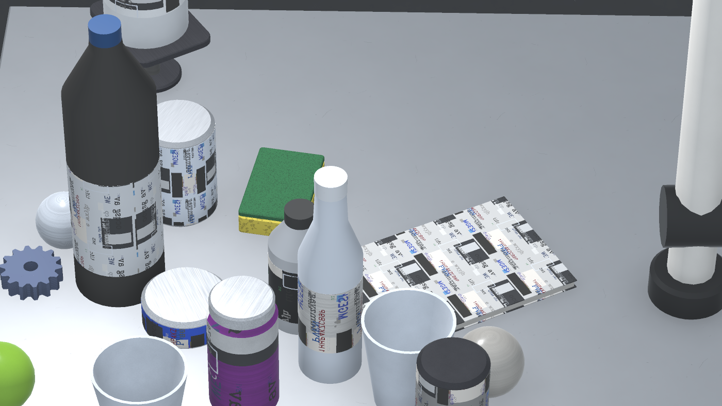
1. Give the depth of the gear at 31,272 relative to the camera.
Around 2.71 m.
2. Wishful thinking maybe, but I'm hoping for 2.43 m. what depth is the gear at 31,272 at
Around 2.71 m.
